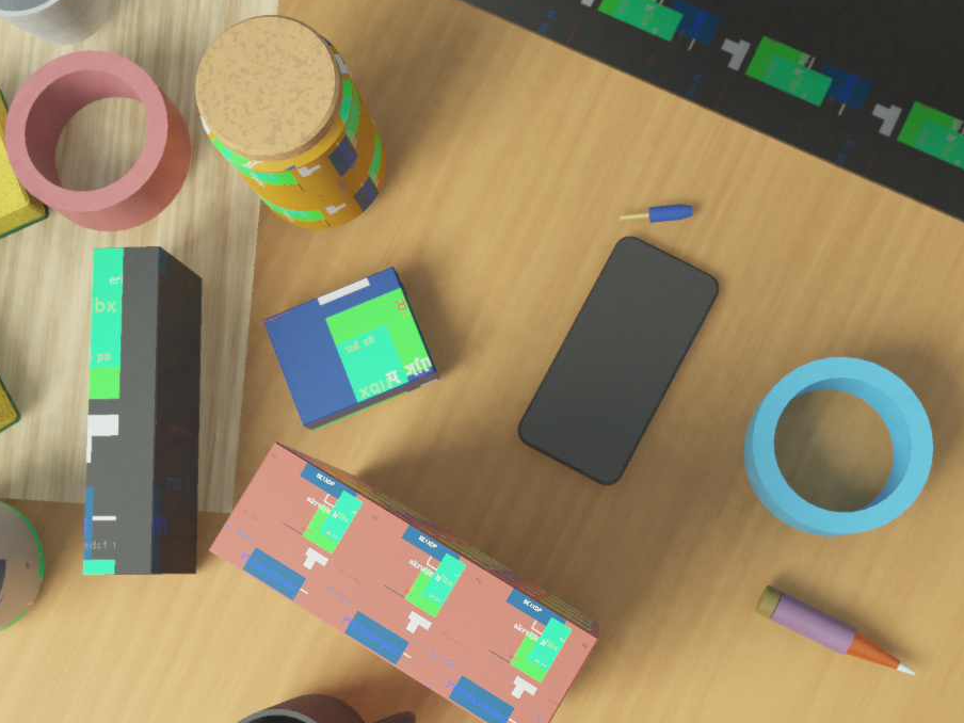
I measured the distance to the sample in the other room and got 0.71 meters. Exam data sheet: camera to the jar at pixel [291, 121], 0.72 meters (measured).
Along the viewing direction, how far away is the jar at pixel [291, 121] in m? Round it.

0.72 meters.

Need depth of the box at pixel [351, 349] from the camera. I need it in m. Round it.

0.82 meters.

